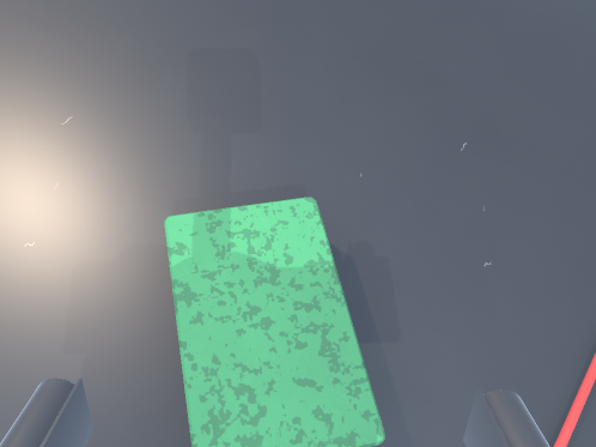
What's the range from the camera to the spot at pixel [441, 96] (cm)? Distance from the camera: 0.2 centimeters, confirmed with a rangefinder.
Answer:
That 0.2 centimeters doesn't fit this picture. I'd estimate 29.2 centimeters.
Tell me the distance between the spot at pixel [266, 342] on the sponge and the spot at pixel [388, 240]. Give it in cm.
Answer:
About 9.3 centimeters.
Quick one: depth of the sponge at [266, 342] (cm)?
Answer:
About 17.4 centimeters.
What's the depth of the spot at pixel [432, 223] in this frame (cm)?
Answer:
About 24.5 centimeters.
